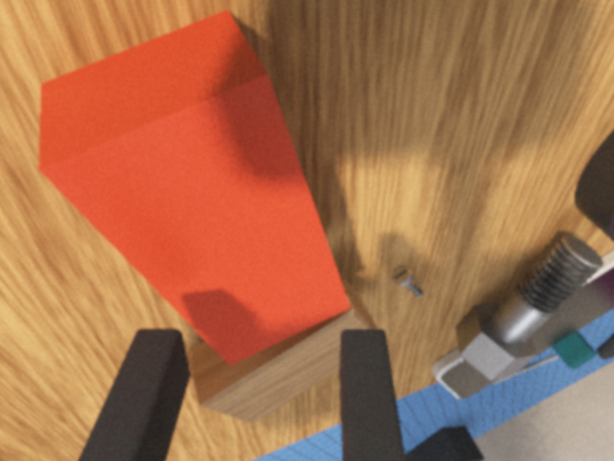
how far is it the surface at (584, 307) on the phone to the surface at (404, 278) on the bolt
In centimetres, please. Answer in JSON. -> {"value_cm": 16}
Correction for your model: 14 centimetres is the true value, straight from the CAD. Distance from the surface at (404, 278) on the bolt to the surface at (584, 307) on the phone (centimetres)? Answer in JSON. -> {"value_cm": 14}
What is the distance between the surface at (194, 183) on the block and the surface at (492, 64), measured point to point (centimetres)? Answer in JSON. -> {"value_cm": 7}
